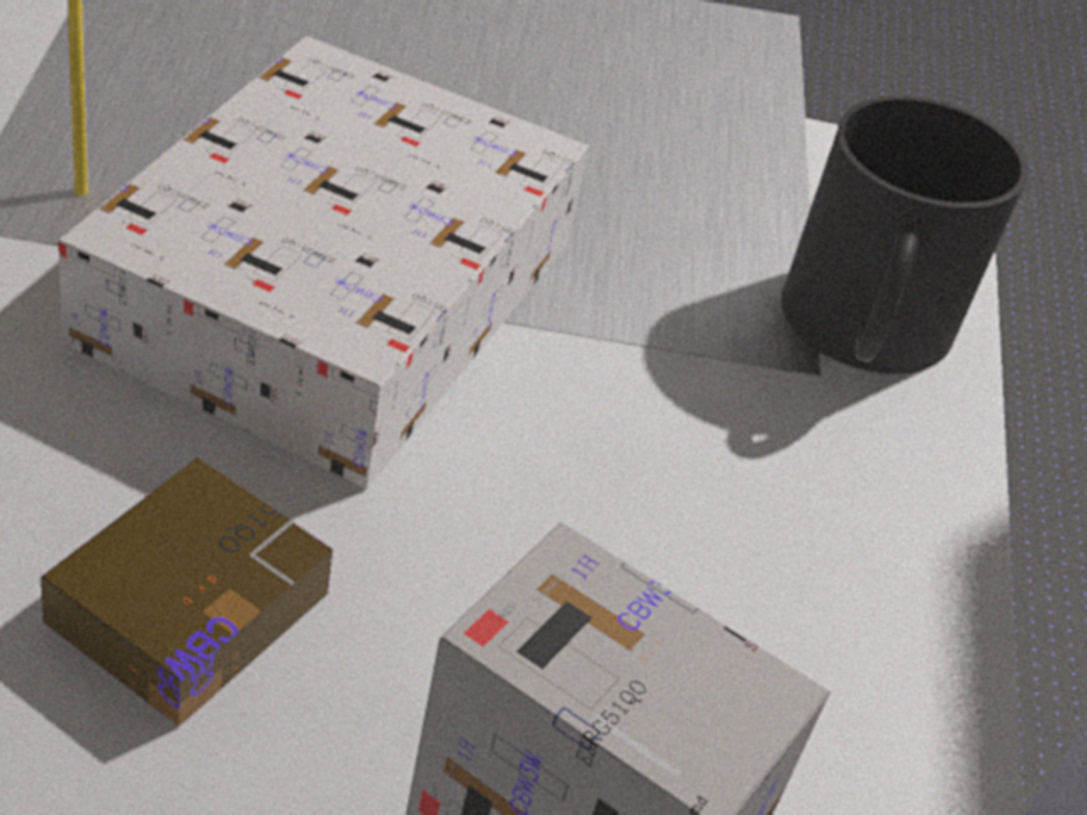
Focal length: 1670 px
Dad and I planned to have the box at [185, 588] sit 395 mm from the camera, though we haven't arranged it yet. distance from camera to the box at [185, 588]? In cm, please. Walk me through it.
Physical span ≈ 9.3 cm
Edge pixels: (96, 663), (271, 507)
Span in the image = √((271 − 96)² + (663 − 507)²) = 234 px
Depth = focal length × physical span ÷ span in the image = 1670 × 9.3 ÷ 234 = 66.4 cm
